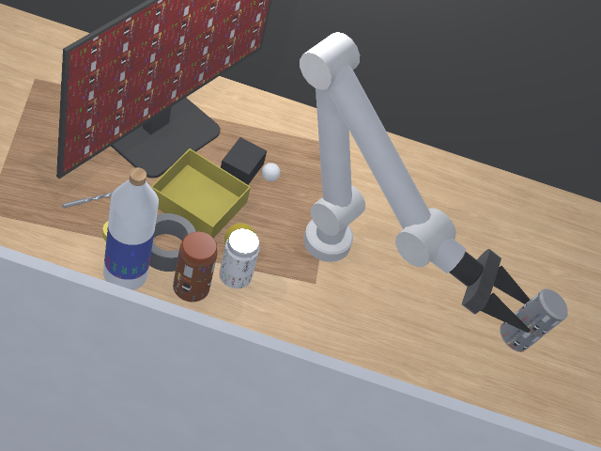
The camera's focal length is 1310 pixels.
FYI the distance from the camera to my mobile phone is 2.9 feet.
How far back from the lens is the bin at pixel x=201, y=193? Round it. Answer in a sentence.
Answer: It's roughly 9 feet from the lens.
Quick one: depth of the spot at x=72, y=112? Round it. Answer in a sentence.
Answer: It's about 8 feet away.
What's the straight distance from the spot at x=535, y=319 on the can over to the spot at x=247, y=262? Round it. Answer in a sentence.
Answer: That's roughly 2 feet.
